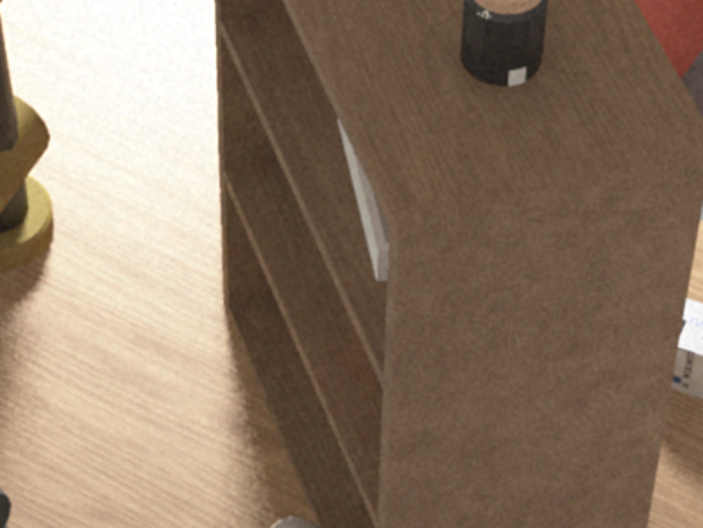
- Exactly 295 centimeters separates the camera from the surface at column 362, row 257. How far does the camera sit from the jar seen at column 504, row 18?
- 268 centimeters
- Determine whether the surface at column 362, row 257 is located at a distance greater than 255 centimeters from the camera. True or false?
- true
